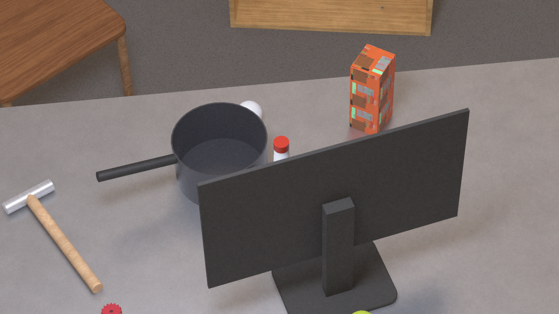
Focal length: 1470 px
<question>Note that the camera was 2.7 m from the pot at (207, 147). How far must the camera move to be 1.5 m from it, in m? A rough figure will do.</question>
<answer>1.2 m</answer>
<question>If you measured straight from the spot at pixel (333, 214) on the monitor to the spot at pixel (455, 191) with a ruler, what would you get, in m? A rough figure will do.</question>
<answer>around 0.2 m</answer>
